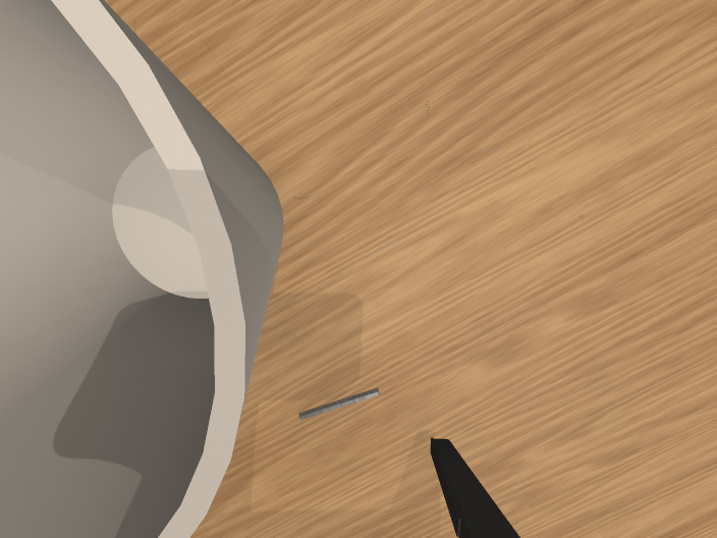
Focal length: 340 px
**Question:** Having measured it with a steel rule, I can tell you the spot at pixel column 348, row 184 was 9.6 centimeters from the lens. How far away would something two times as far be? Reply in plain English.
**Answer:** It works out to 19.2 centimeters.

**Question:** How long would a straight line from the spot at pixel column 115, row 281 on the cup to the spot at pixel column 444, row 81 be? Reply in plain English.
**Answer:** It comes to 10 centimeters.

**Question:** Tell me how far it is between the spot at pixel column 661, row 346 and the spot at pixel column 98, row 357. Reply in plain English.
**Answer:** It comes to 15.7 centimeters.

